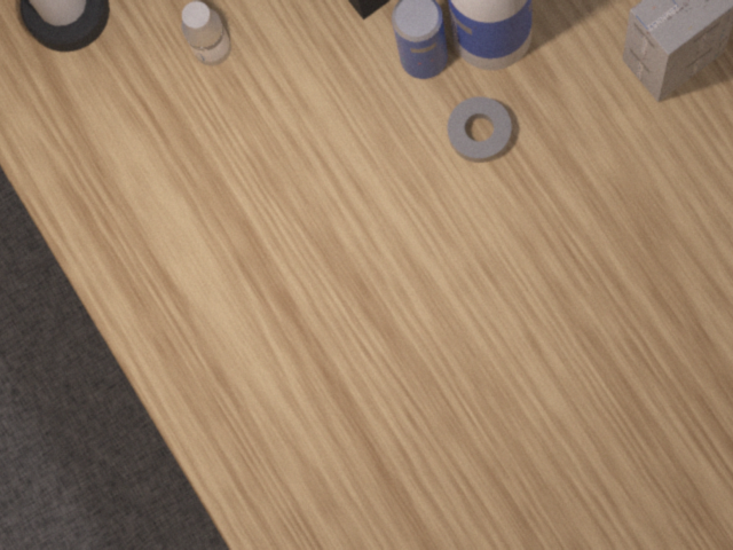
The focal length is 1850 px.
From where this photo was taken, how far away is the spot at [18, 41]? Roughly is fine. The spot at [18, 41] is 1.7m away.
1.7m

